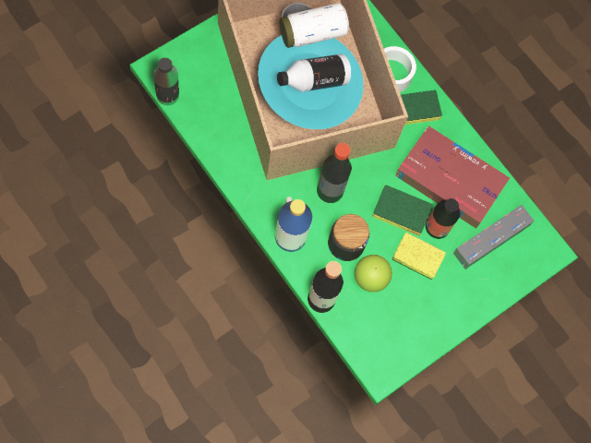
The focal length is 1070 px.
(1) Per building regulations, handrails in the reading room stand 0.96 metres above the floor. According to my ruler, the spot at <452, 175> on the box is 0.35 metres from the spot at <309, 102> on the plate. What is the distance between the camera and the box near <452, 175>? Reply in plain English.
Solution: The z-distance from the camera to the box near <452, 175> is 2.34 metres.
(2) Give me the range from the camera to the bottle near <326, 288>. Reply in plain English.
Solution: The range from the camera to the bottle near <326, 288> is 2.11 metres.
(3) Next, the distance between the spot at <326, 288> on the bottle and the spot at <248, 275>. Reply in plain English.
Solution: From the spot at <326, 288> on the bottle to the spot at <248, 275> it is 0.96 metres.
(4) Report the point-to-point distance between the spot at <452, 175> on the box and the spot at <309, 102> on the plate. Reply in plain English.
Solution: A straight line from the spot at <452, 175> on the box to the spot at <309, 102> on the plate would be 0.35 metres long.
